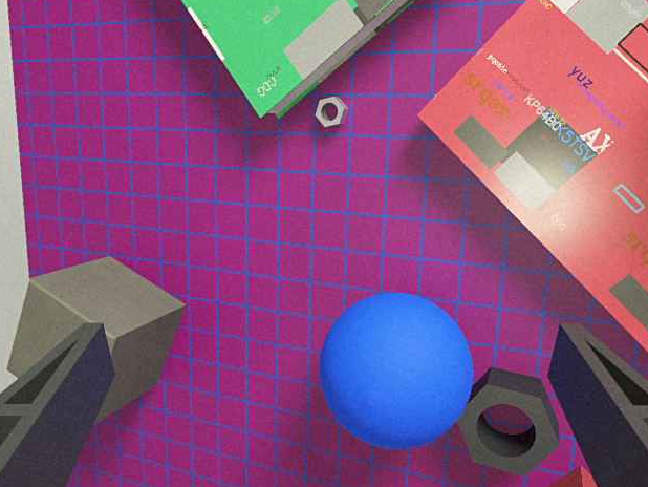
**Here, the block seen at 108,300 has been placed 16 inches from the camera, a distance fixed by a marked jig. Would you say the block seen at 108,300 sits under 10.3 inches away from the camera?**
no

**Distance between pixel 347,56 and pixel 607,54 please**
I get 6 inches.

